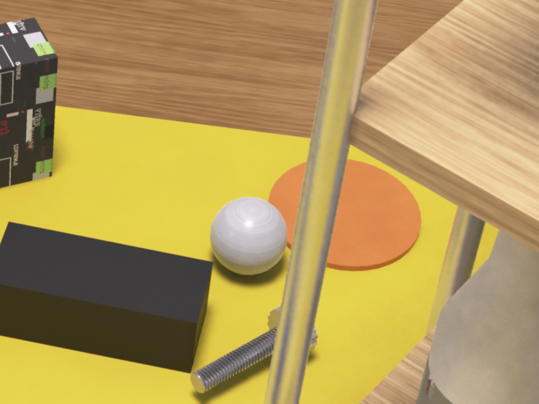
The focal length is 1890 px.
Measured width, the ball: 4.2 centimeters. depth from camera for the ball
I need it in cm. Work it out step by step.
Physical size = 4.2 cm, as given
Opposite edges: (210, 243), (286, 228)
Apparent size = sqrt((286 - 210)**2 + (243 - 228)**2) = 77 px
Distance = focal length * physical size / apparent size = 1890 * 4.2 / 77 = 103.1 cm
